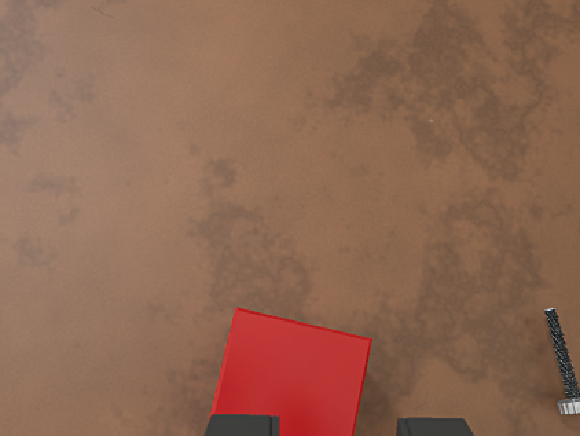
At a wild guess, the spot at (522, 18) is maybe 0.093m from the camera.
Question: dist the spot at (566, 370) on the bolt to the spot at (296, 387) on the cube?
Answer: about 0.102m

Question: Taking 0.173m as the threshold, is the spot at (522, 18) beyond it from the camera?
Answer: yes

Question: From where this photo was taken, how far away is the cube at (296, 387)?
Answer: about 0.178m

